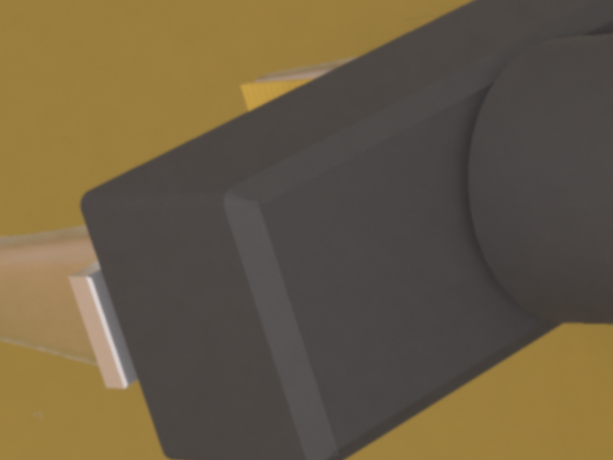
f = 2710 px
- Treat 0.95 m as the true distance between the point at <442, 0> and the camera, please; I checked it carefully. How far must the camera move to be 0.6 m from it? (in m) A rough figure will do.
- 0.35 m
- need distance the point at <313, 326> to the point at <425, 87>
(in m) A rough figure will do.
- 0.05 m
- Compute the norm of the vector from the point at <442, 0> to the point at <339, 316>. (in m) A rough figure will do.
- 0.55 m
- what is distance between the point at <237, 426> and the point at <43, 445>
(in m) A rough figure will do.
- 0.43 m
